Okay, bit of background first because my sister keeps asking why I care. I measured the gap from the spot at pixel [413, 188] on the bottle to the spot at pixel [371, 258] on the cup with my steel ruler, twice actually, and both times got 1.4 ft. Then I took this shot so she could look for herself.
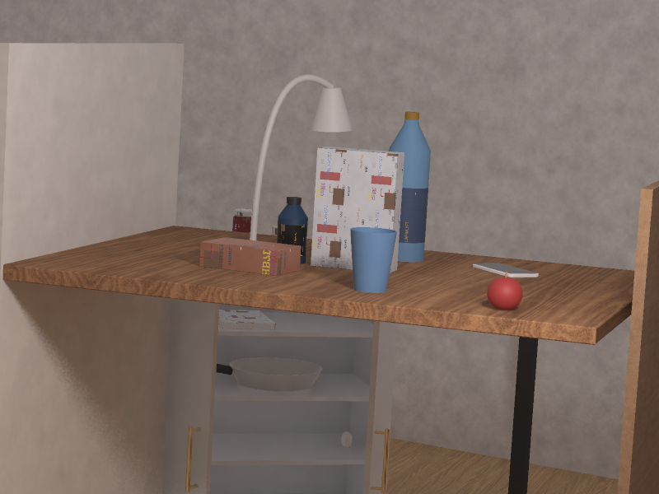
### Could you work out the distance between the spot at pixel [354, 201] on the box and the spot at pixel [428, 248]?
It comes to 7.6 ft.

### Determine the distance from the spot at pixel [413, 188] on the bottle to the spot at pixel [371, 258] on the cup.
It comes to 1.4 ft.

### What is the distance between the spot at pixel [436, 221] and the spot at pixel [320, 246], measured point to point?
7.5 ft

